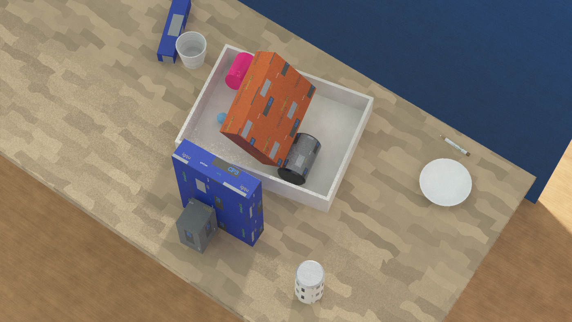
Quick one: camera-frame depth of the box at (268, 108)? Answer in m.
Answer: 2.41 metres.
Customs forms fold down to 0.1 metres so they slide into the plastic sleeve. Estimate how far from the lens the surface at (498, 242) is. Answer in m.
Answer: 3.33 metres.
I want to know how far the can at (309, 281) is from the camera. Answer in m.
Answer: 2.29 metres.
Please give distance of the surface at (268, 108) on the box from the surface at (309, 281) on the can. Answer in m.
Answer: 0.42 metres.
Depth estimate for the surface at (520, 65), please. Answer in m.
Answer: 2.83 metres.
